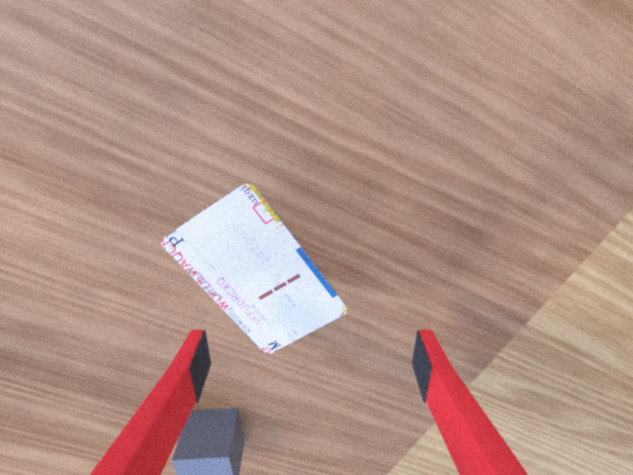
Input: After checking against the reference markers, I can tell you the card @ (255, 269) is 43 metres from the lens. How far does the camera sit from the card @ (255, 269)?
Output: That 43 metres doesn't fit this picture. I'd estimate 0.18 metres.
